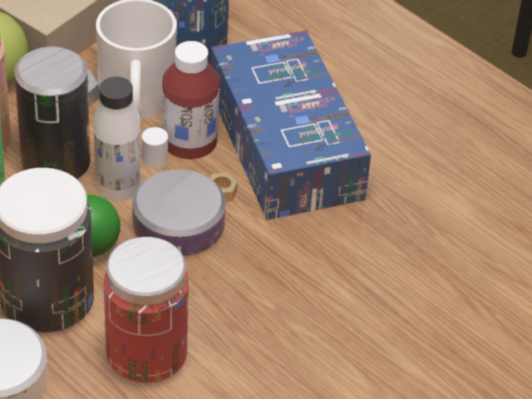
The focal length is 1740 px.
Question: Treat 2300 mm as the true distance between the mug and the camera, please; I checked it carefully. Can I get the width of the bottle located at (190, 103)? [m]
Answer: 0.07 m

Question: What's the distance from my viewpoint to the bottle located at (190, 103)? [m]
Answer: 2.26 m

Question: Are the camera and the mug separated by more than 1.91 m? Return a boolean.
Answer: true

